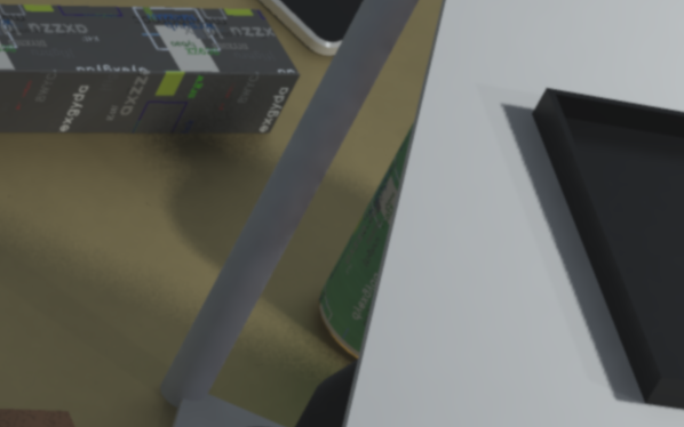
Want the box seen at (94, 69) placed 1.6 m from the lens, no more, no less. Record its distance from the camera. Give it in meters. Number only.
2.1
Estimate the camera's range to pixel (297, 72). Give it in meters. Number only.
2.2
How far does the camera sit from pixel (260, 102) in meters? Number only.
2.2
